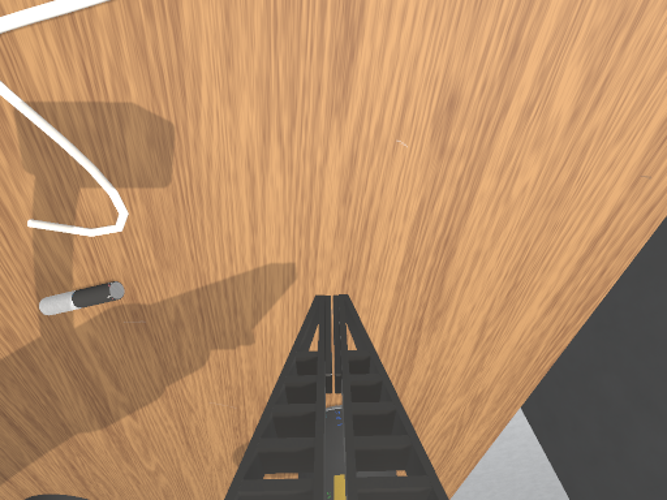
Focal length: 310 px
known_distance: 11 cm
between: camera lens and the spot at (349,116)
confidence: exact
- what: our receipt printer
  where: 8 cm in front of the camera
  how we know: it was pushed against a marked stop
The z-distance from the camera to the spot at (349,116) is 11 cm.
